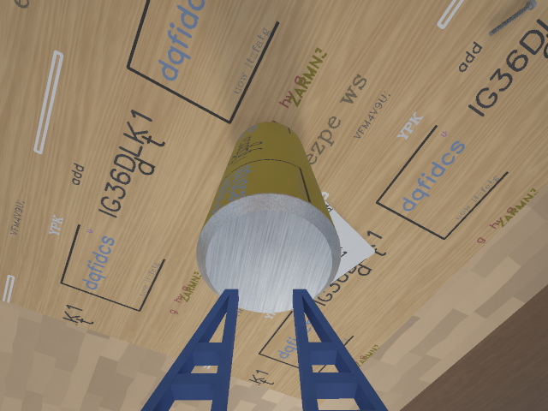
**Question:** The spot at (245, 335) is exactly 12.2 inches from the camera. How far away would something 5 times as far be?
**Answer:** Going by the figure you gave, it's 61 inches.

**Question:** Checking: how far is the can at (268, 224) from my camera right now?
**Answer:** 3.8 inches.

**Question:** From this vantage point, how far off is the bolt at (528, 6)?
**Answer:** The camera is 7.2 inches from the bolt at (528, 6).

